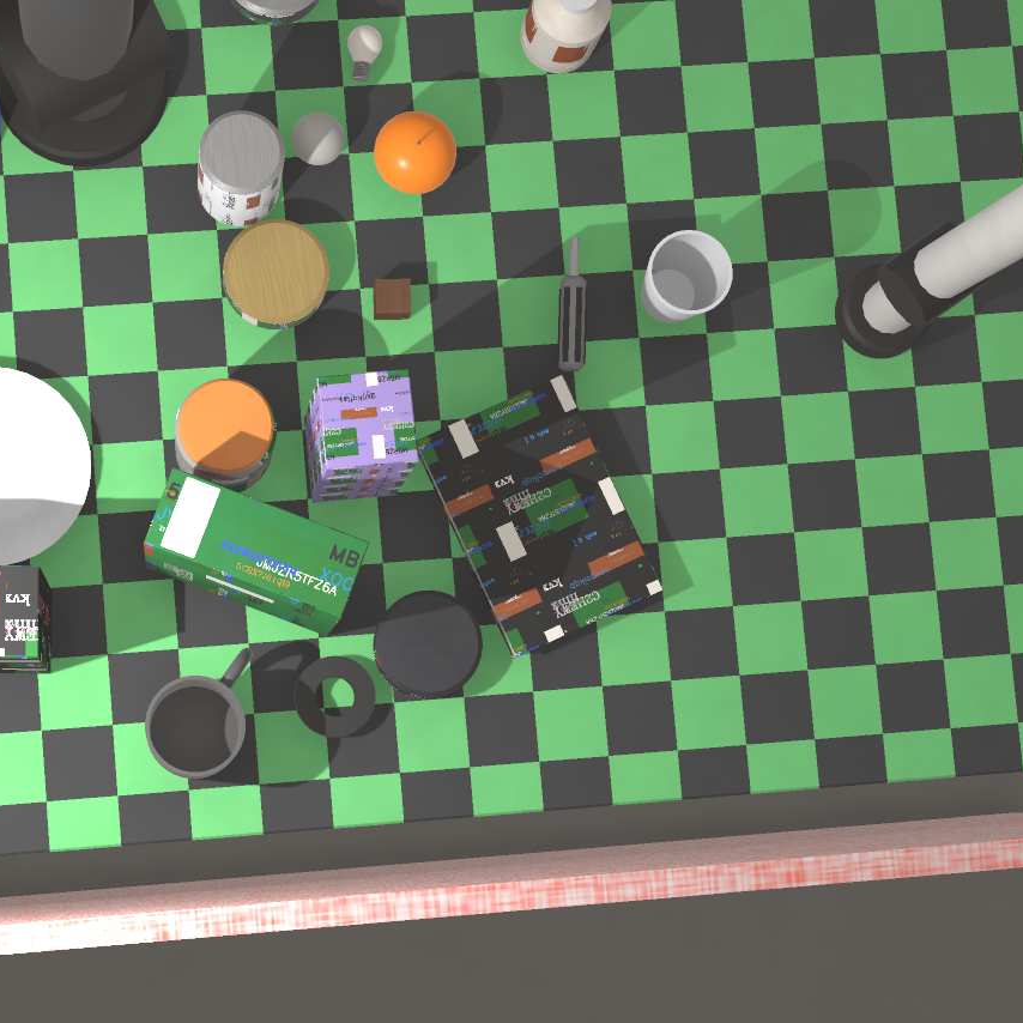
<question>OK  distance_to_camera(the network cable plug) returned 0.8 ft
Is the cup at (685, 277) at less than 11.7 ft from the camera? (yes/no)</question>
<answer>yes</answer>
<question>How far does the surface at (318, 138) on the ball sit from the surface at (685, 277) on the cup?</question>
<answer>1.1 ft</answer>
